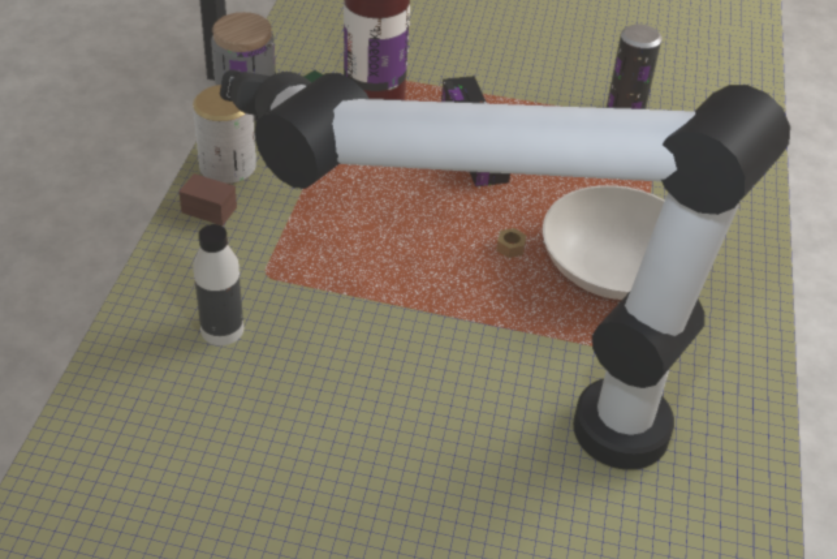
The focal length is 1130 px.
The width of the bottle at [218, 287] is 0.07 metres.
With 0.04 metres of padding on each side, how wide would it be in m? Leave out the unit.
0.15
